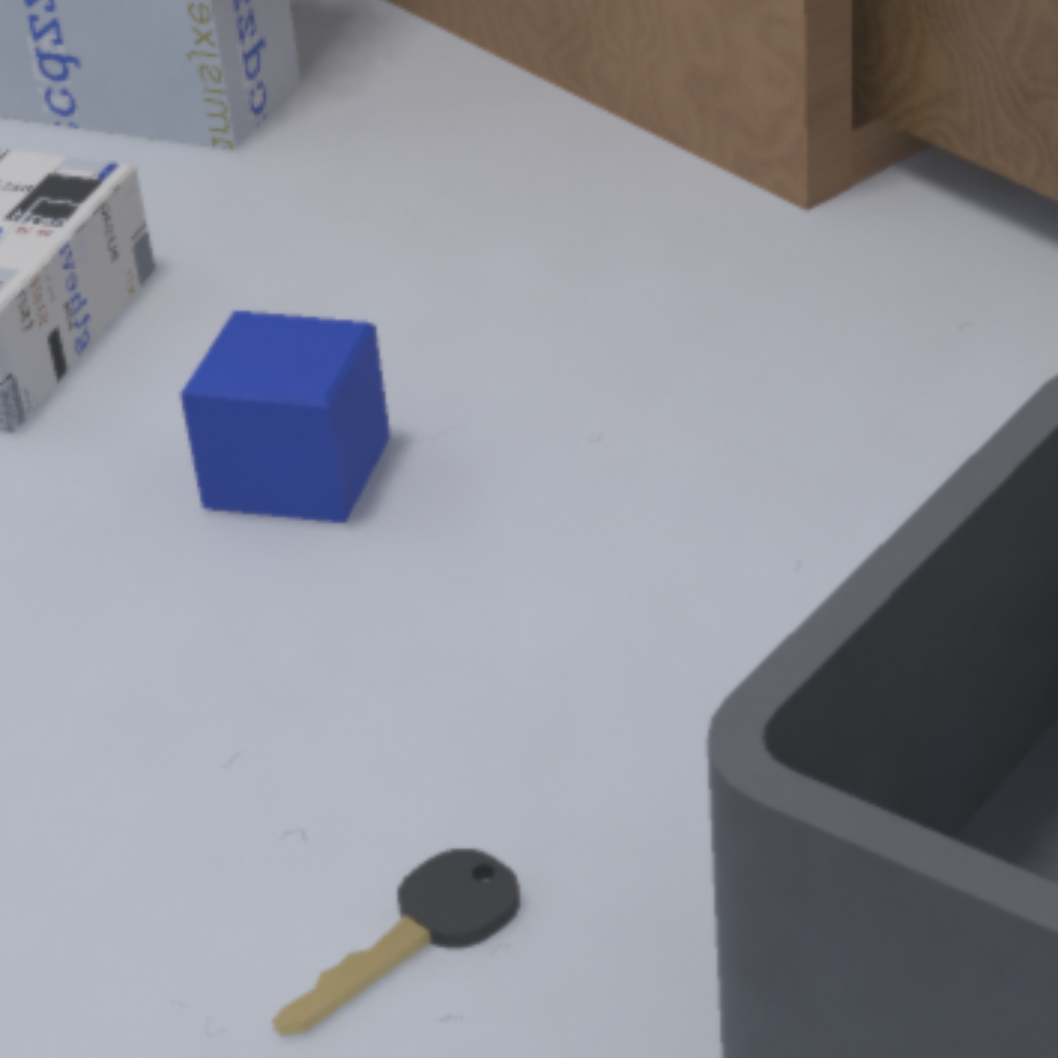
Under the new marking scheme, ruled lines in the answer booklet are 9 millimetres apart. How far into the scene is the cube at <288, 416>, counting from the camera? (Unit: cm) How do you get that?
True span ~ 4.4 cm
Endpoints: (182, 407), (387, 425)
Span in pixels = sqrt((387 - 182)**2 + (425 - 407)**2) = 206 px
Focal length ~ 2620 px
Depth = focal length * true span / span in pixels = 2620 * 4.4 / 206 = 56.0 cm
